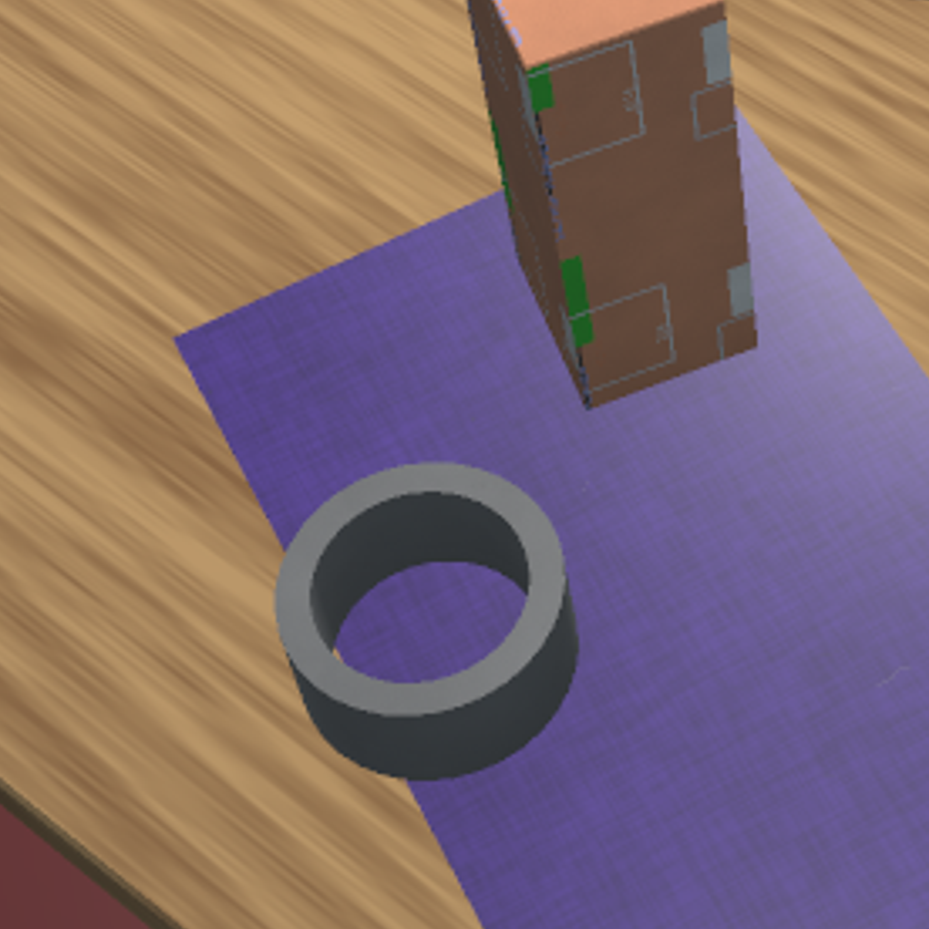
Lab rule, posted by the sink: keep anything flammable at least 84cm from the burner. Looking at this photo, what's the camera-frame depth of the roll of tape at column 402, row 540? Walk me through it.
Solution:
True span ≈ 9.6 cm
Edges: (294, 666), (565, 576)
Apparent span = sqrt((565 - 294)^2 + (666 - 576)^2) = 286 px
Focal length ≈ 3100 px
Distance = focal length * true span / apparent span = 3100 * 9.6 / 286 = 104.1 cm
